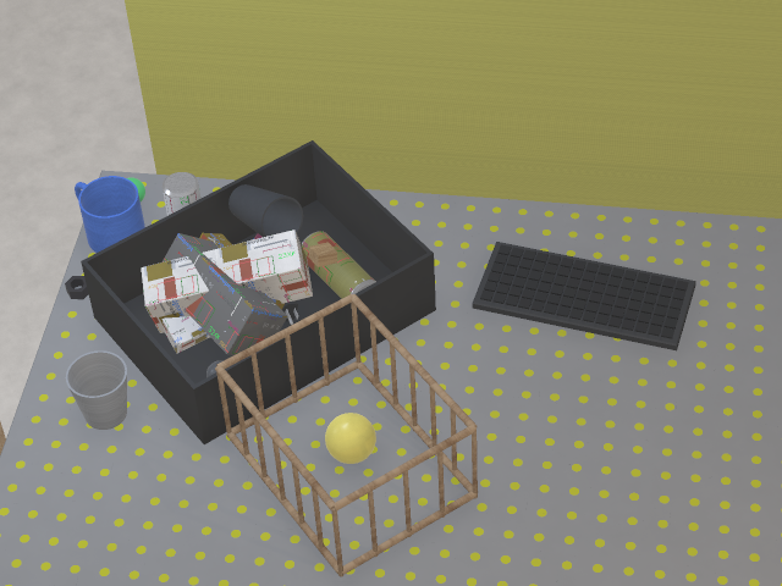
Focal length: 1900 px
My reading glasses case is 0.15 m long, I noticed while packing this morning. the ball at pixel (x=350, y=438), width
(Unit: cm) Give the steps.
Depth ≈ 253.5 cm
Opposite edges: (325, 438), (375, 438)
Size in the image = 375 - 325 = 50 px
True size = depth · size in the image / focal length = 253.5 · 50 / 1900 = 6.7 cm
